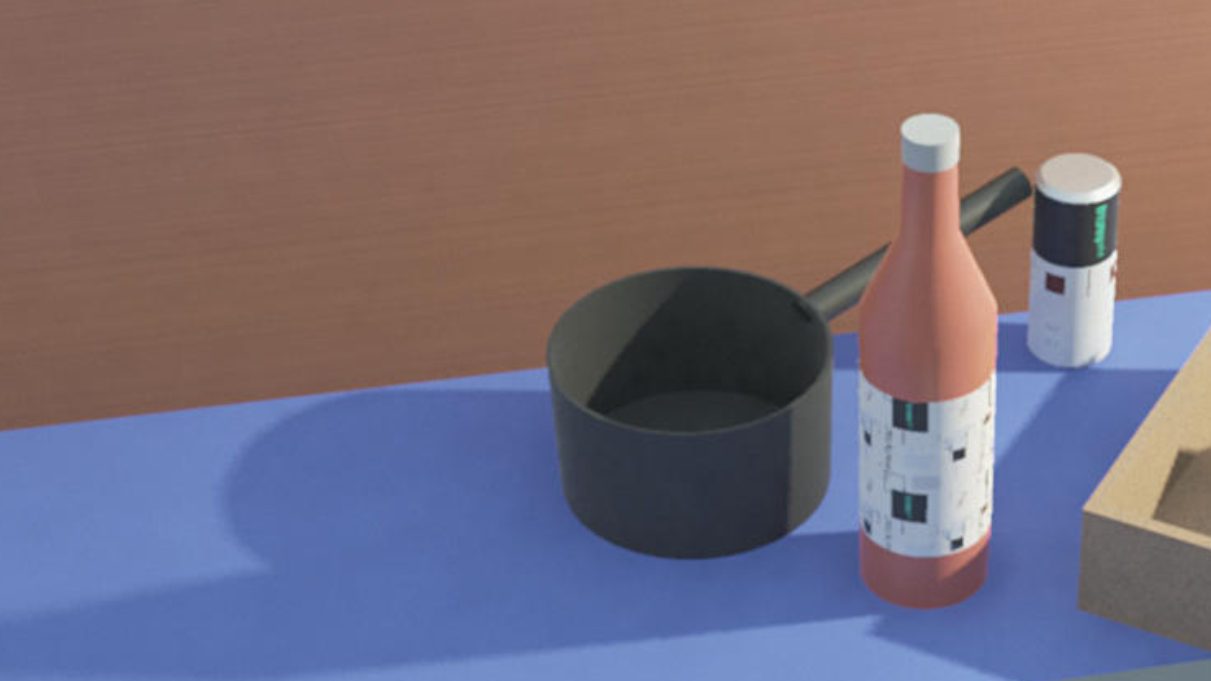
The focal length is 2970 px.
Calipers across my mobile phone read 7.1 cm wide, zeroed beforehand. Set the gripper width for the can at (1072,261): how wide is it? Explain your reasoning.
Distance from the camera ≈ 185.3 cm
Opposite edges: (1031, 259), (1113, 264)
Apparent size = √((1113 − 1031)² + (264 − 259)²) = 82 px
Real size = distance from the camera × apparent size / focal length = 185.3 × 82 / 2970 = 5.1 cm
